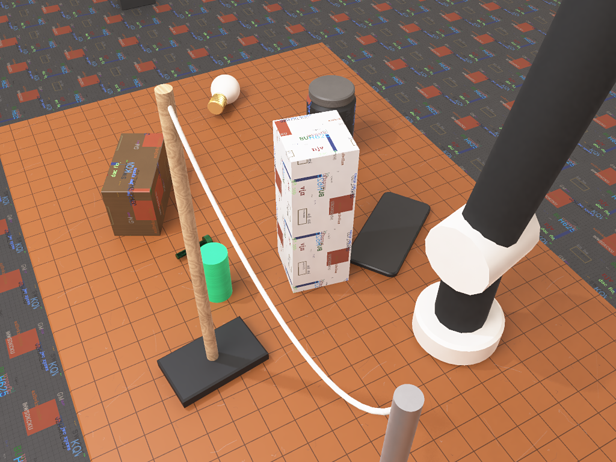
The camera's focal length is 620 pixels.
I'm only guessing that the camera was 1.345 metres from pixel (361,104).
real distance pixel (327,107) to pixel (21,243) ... 1.357 metres
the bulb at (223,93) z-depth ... 0.992 metres
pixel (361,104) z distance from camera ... 1.036 metres
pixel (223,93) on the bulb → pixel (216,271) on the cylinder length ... 0.397 metres
